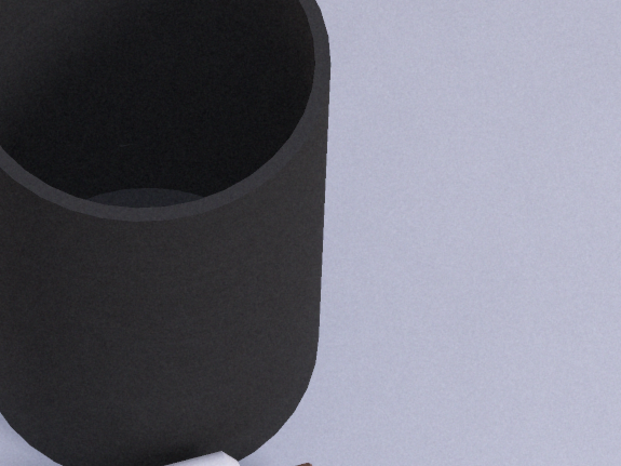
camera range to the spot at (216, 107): 100.9 centimetres
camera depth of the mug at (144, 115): 101.7 centimetres
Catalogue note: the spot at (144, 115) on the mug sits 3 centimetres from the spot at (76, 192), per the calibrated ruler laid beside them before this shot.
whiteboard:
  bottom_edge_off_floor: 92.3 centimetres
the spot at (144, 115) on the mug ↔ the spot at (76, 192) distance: 3 centimetres
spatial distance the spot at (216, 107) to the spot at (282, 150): 8.4 centimetres
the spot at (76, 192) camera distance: 104.3 centimetres
